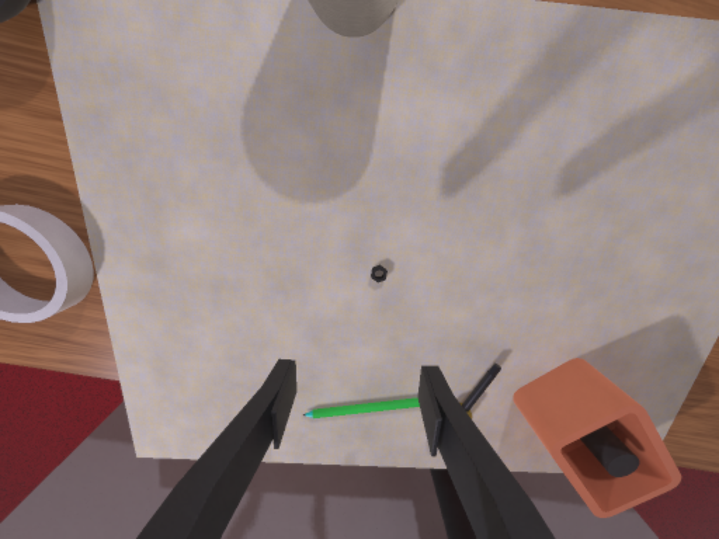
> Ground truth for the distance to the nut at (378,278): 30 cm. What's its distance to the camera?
30 cm
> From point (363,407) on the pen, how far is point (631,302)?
32.4 cm
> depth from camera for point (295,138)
26.2 cm
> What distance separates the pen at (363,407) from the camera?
34.9 cm
